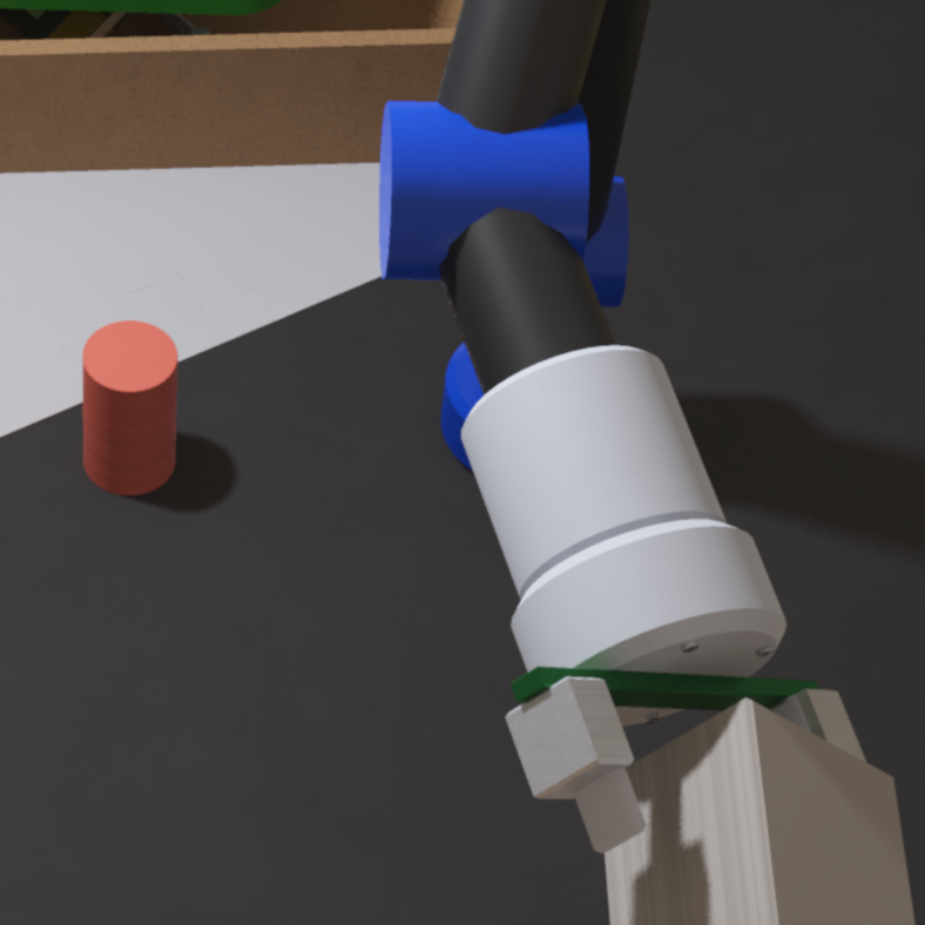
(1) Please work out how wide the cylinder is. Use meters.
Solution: I'd put it at 0.04 m.
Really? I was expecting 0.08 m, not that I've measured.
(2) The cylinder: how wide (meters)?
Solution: 0.04 m
